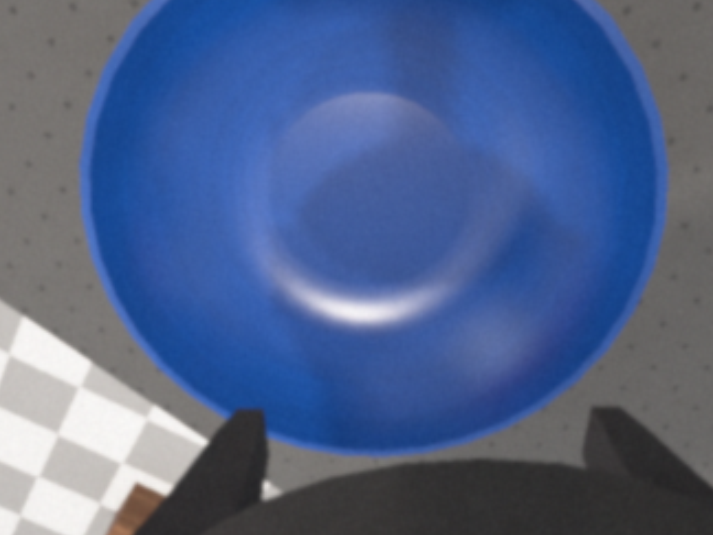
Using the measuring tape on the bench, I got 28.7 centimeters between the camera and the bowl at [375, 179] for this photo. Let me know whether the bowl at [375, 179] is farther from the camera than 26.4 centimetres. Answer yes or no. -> Yes.
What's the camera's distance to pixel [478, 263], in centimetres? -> 30.1 centimetres.
